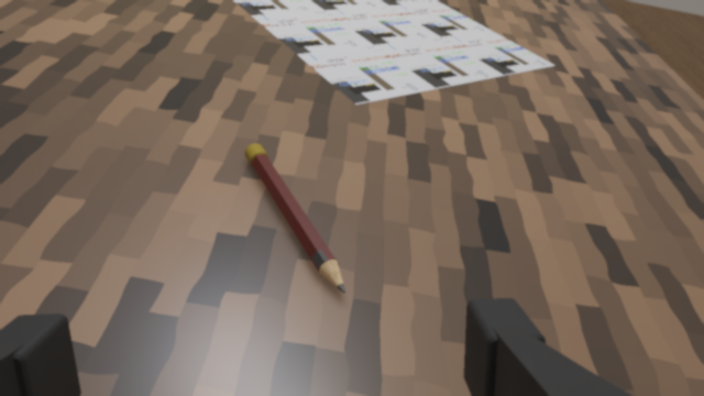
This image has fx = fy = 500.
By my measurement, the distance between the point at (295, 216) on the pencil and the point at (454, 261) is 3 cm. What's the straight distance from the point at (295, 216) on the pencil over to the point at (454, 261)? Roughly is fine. The vector from the point at (295, 216) on the pencil to the point at (454, 261) has a length of 3 cm.
